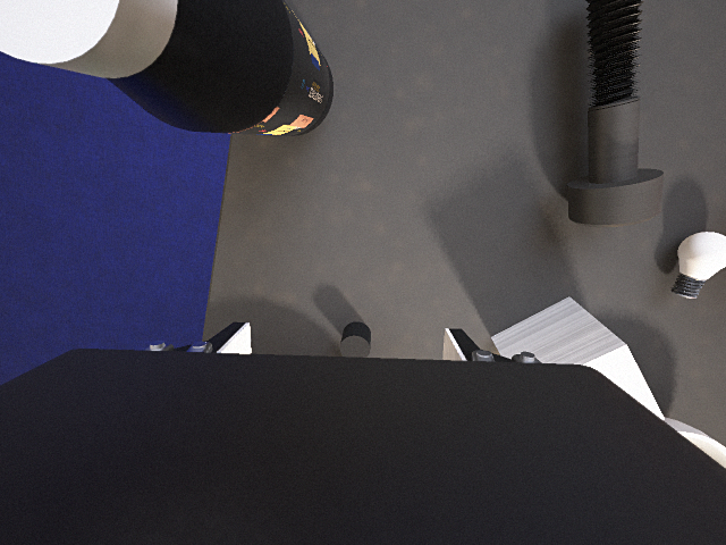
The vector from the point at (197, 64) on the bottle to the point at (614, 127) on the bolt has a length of 16.9 centimeters.
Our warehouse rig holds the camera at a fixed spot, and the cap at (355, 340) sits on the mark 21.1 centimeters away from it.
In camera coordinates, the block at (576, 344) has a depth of 17.9 centimeters.
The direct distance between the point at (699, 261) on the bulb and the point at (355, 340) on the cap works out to 19.1 centimeters.
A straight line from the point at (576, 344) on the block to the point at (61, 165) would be 122.1 centimeters long.
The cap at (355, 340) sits 21.1 centimeters from the camera.
